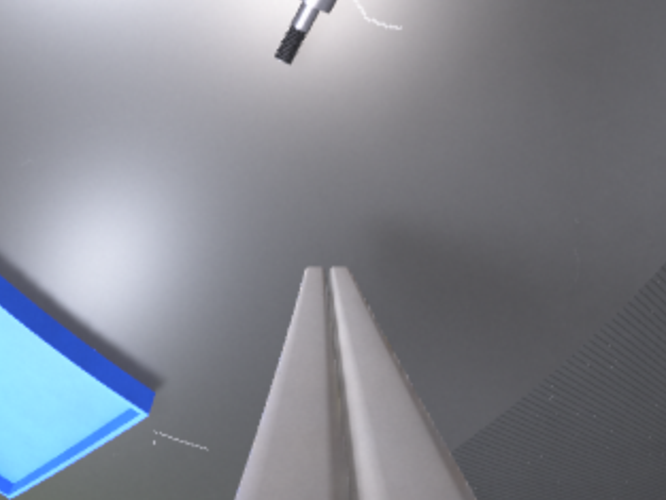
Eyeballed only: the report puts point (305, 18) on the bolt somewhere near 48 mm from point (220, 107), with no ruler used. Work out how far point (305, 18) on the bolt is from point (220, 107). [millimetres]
That's roughly 41 mm.
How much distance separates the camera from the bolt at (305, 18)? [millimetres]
Depth: 134 mm.
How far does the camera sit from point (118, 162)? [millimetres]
Estimated at 164 mm.
